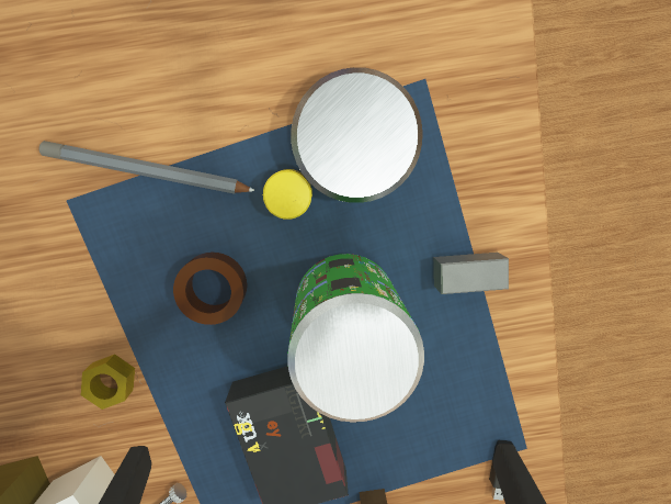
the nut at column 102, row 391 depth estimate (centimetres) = 36.5
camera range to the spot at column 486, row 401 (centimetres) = 38.7
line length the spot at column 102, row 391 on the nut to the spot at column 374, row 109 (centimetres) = 28.6
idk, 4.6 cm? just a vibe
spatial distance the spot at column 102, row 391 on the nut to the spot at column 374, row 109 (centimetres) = 28.6
